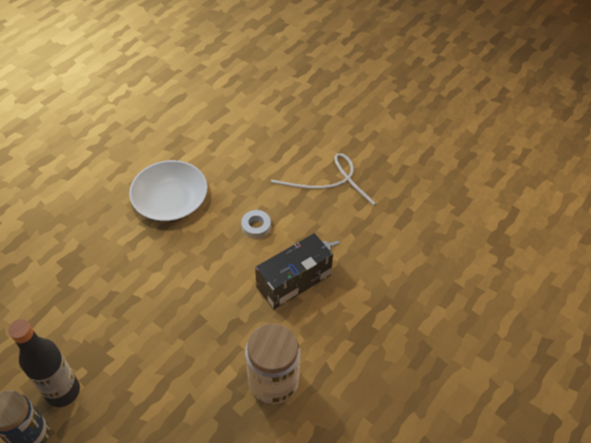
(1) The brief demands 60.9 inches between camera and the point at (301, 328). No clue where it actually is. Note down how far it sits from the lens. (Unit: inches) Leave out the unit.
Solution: 47.1
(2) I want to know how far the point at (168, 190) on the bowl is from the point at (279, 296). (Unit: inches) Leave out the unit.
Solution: 14.4
